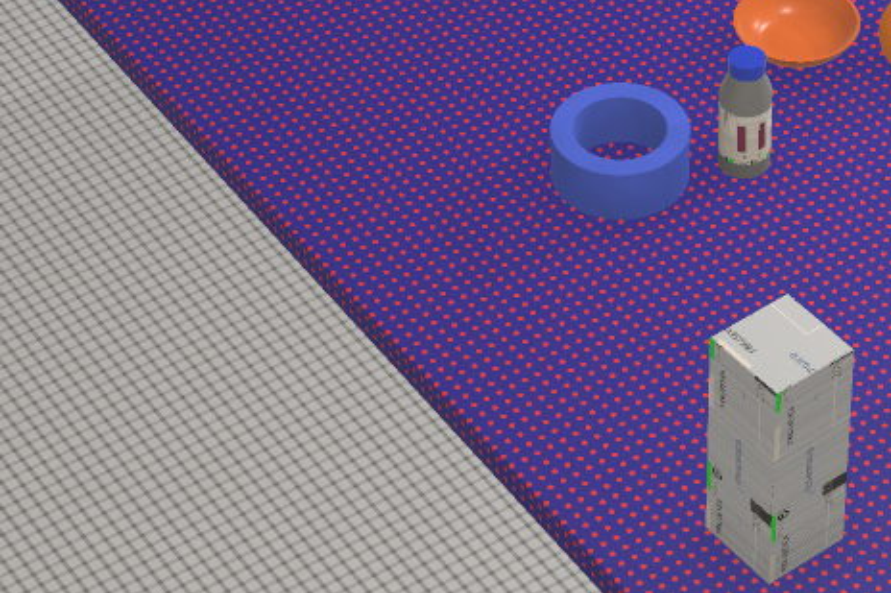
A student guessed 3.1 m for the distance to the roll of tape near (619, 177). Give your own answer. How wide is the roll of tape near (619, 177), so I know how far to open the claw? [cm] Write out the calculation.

Distance ≈ 294.4 cm
Edges: (552, 150), (688, 150)
Apparent size = 688 - 552 = 136 px
Focal length ≈ 3700 px
True size = distance · apparent size / focal length = 294.4 · 136 / 3700 = 10.8 cm
